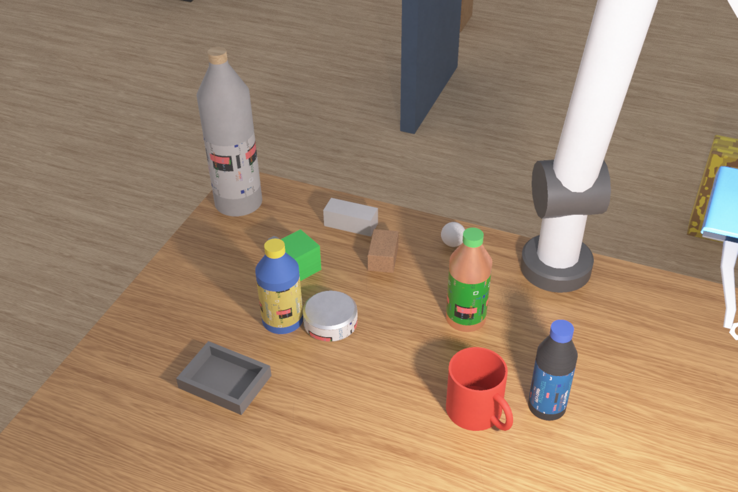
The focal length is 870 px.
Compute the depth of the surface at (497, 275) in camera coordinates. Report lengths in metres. 1.455m
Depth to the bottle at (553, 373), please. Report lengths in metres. 1.164m
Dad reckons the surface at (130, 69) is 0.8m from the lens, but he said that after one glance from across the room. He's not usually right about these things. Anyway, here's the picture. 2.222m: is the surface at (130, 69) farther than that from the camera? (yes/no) Yes
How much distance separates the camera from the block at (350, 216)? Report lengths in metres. 1.52m
